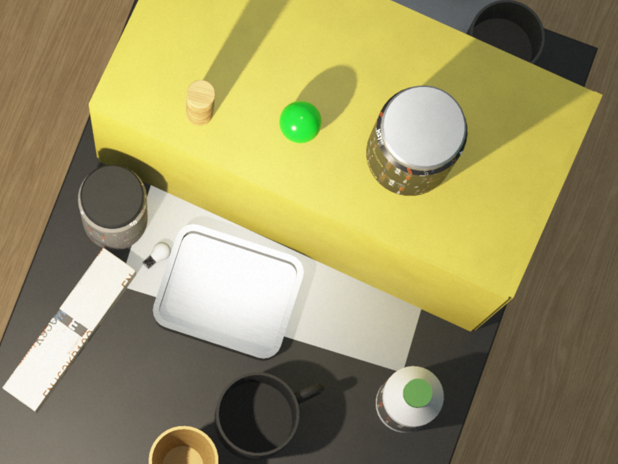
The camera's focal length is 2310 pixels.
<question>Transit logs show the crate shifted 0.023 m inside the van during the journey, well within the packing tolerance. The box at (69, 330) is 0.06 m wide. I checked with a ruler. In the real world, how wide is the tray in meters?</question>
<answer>0.19</answer>
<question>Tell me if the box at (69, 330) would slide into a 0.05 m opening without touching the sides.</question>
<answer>no</answer>
